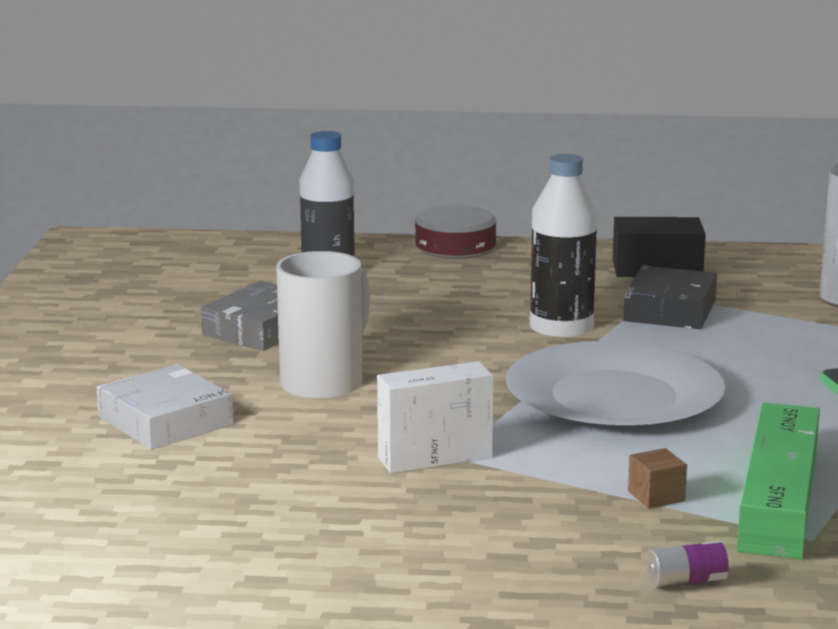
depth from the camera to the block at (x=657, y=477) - 1.3 meters
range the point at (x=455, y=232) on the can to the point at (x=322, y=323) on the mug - 0.4 meters
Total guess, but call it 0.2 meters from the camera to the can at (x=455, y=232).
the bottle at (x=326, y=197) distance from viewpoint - 1.8 meters
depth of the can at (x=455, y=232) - 1.9 meters
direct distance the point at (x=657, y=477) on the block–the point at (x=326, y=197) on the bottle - 0.6 meters
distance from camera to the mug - 1.5 meters
